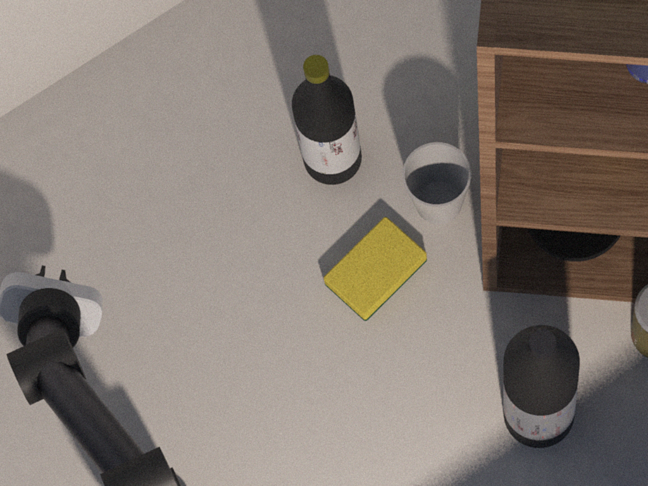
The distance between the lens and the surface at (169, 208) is 3.18 metres.
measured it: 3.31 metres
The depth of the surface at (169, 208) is 3.31 metres.
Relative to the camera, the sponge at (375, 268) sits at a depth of 3.23 metres.
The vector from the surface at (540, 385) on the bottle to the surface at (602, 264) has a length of 0.35 metres.
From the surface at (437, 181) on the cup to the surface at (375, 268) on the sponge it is 0.15 metres.
